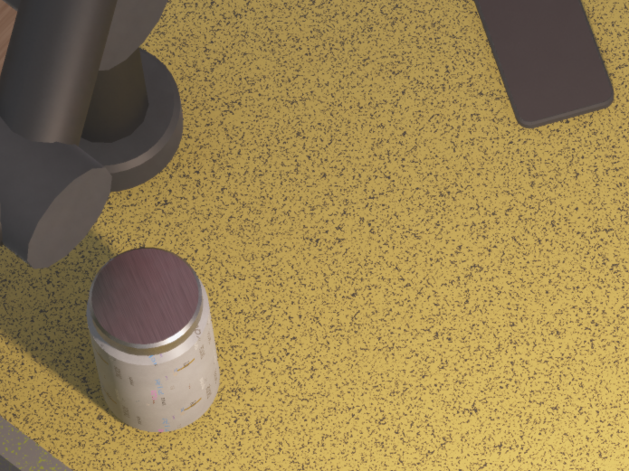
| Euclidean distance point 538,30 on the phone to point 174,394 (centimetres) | 39 |
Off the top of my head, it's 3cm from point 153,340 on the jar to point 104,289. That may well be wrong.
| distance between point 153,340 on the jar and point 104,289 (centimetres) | 5 |
